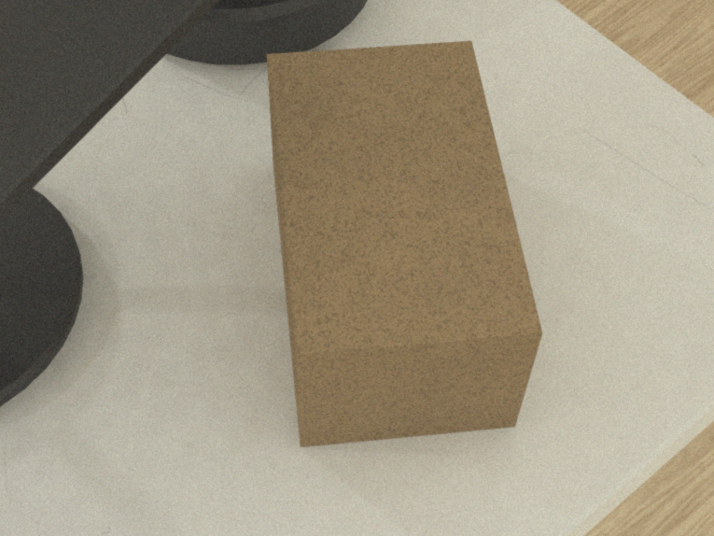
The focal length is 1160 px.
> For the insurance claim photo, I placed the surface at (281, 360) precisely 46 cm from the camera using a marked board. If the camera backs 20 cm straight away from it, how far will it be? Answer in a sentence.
That comes to 66 cm.
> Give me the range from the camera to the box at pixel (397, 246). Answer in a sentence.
That's 40.6 cm.
